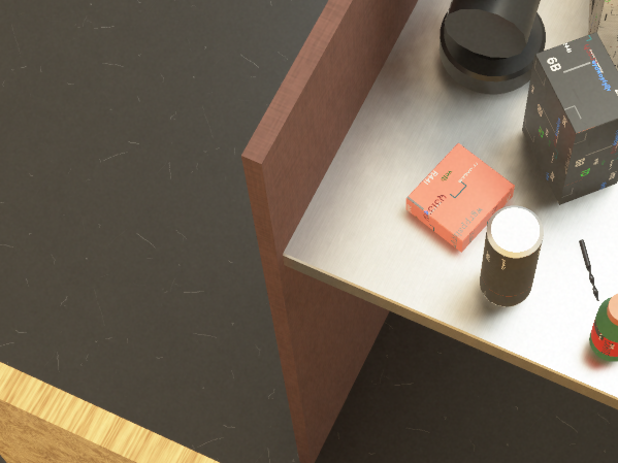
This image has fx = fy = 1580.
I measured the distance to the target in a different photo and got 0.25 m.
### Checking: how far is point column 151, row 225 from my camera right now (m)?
~2.47 m

